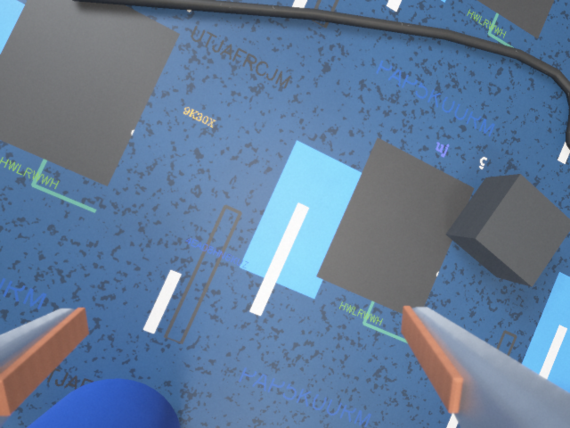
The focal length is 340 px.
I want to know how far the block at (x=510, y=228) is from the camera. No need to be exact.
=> Depth: 15 cm.
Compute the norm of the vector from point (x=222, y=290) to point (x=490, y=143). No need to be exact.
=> 15 cm
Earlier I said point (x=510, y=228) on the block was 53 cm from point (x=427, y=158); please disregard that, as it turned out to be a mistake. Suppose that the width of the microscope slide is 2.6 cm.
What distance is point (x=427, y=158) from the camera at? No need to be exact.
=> 17 cm, roughly.
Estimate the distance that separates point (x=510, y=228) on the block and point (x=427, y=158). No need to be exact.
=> Just about 5 cm.
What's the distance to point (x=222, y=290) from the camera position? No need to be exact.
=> About 16 cm.
